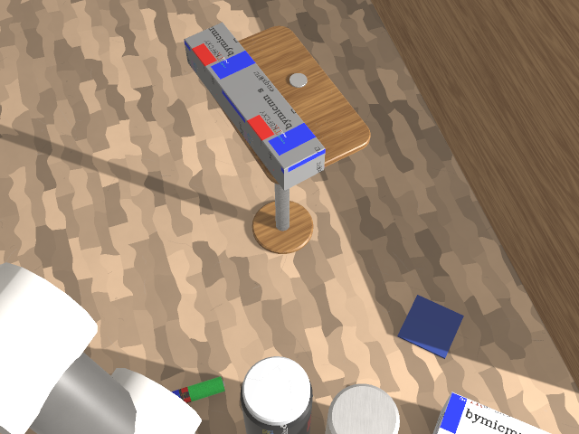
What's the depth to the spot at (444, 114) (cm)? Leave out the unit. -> 161.8
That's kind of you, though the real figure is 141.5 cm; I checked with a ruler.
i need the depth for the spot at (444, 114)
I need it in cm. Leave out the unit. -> 141.5
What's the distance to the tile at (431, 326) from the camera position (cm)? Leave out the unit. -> 83.3
